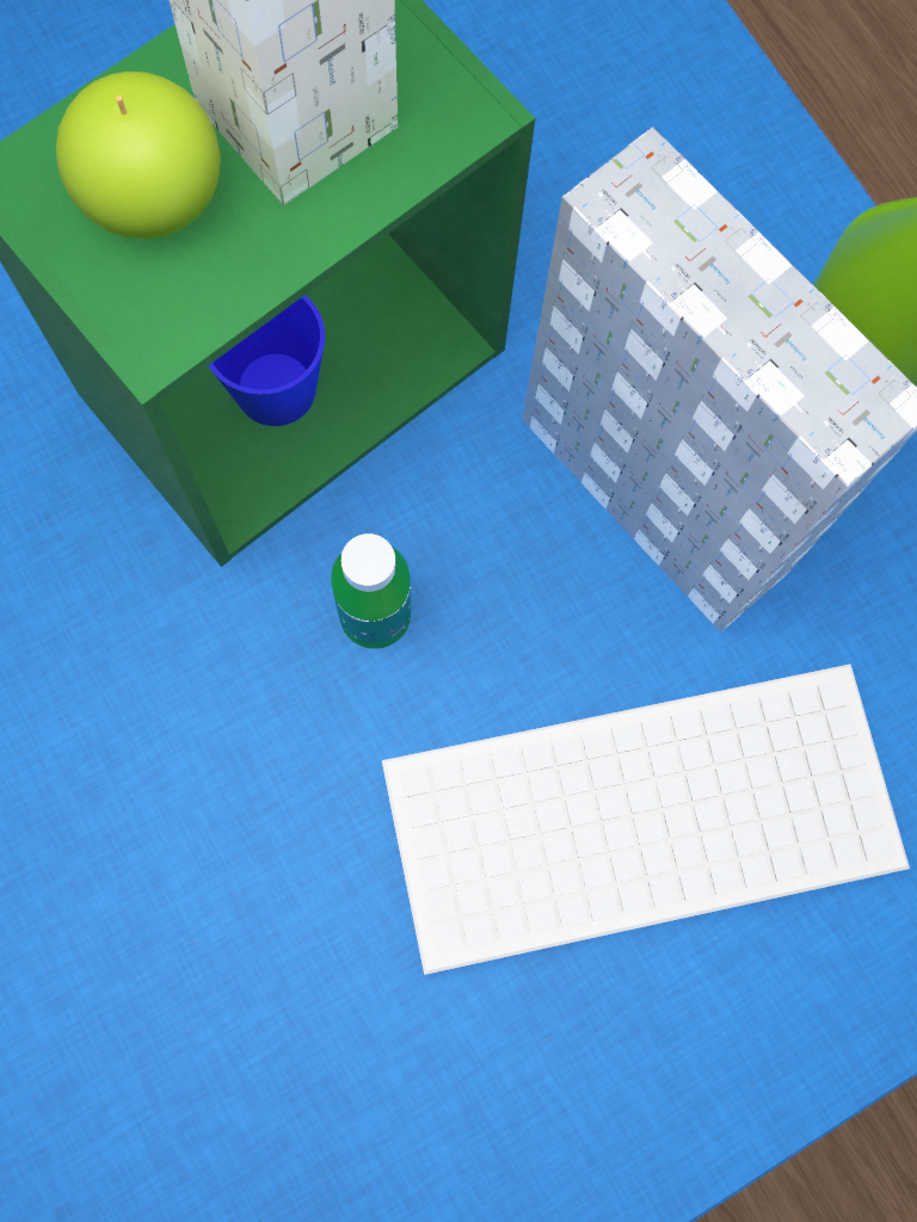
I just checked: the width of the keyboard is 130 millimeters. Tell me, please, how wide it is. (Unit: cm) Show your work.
Actual span = 13.0 cm, as given
So the width is 13.0 cm.
